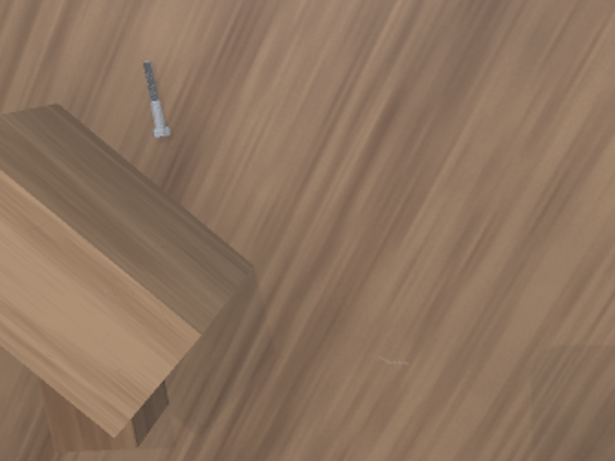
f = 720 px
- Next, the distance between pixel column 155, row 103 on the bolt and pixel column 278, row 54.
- 1.6 in
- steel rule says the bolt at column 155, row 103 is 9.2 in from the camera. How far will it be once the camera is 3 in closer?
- 6.2 in
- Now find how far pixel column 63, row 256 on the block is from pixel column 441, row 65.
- 4.9 in
